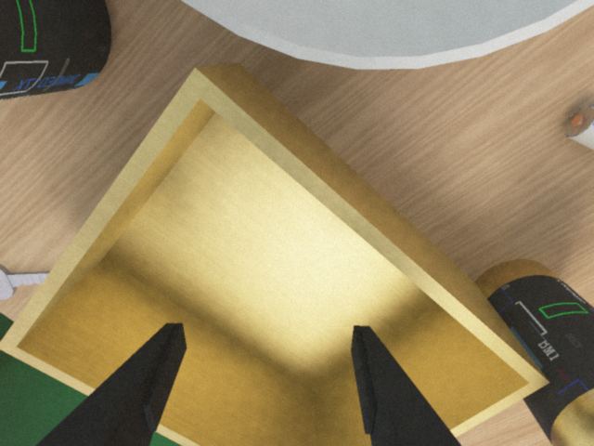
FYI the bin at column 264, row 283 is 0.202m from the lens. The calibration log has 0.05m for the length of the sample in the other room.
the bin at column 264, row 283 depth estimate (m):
0.202
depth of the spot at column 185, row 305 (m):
0.209
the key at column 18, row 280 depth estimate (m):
0.204
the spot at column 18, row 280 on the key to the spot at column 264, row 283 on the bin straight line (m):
0.141
